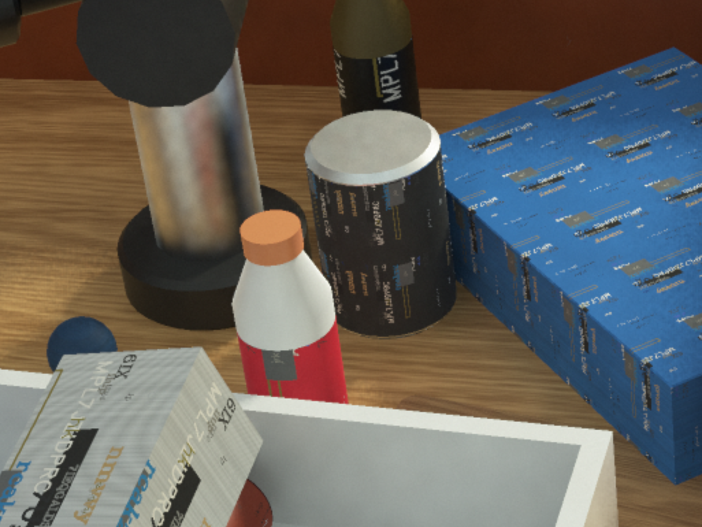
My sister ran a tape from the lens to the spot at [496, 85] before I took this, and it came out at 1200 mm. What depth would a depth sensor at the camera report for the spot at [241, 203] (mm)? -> 1031
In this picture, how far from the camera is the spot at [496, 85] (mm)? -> 1200
